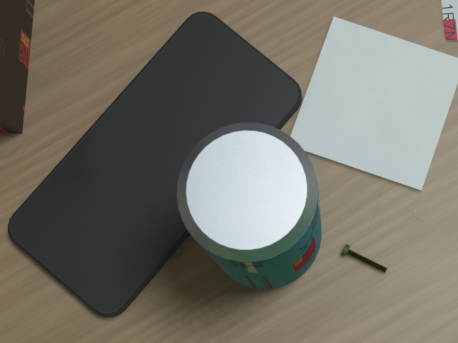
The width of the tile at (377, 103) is 68 mm.
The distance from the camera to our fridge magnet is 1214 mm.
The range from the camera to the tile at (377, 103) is 600 mm.
